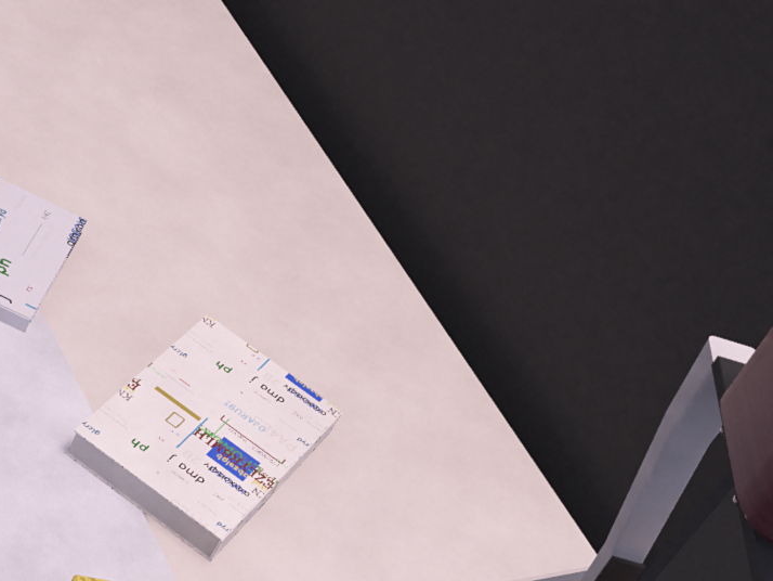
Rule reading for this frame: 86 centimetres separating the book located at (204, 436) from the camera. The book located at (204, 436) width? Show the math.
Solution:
Depth ~ 86.0 cm, as given
Edge pixels: (132, 379), (278, 488)
Size in pixels = sqrt((278 - 132)**2 + (488 - 379)**2) = 182 px
Focal length ~ 1800 px
Real size = depth * size in pixels / focal length = 86.0 * 182 / 1800 = 8.7 cm
